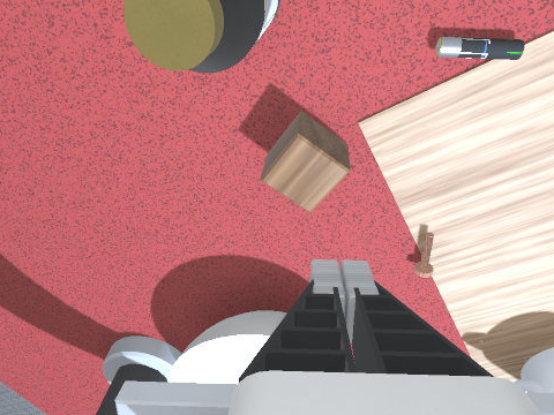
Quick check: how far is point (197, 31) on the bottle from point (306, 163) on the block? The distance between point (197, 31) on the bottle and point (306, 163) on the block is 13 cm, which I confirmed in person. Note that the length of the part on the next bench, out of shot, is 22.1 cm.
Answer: 13 cm
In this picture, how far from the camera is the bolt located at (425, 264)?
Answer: 33.4 cm
